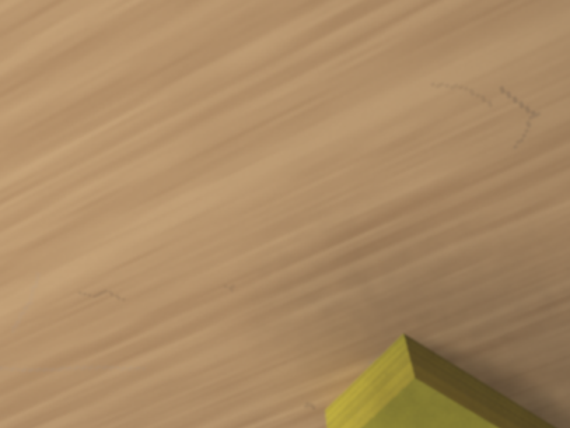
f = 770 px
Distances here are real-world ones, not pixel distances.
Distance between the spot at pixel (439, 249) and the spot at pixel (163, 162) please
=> Estimated: 58 millimeters.
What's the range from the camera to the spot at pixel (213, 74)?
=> 139 millimeters from the camera.
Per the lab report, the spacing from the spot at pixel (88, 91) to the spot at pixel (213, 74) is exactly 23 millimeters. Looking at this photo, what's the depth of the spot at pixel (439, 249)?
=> It's 158 millimeters away.
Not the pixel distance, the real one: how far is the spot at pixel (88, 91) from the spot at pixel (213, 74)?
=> That's given as 23 millimeters.
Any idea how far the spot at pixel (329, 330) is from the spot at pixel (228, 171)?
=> I get 44 millimeters.
